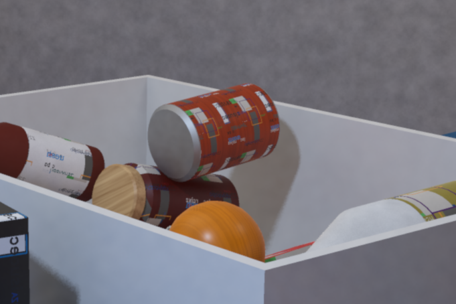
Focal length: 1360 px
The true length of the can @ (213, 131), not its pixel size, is 13 centimetres.
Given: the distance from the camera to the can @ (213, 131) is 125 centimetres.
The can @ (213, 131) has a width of 7 centimetres.
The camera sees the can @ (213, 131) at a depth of 125 centimetres.
